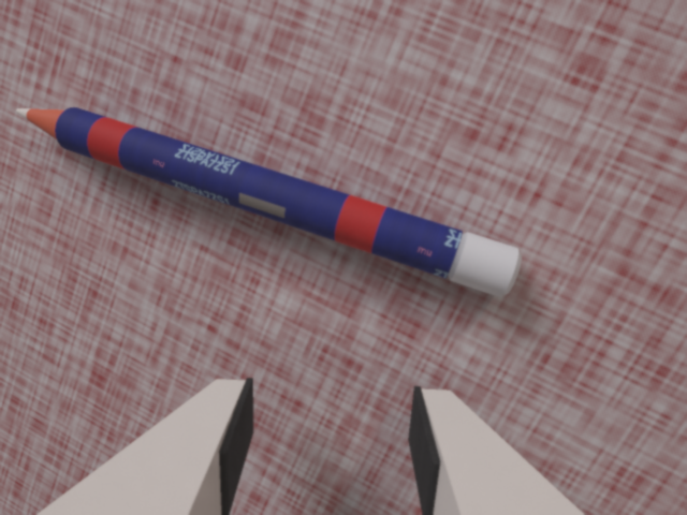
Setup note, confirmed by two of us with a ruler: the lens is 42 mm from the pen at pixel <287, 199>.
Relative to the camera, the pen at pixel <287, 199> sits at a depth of 42 mm.
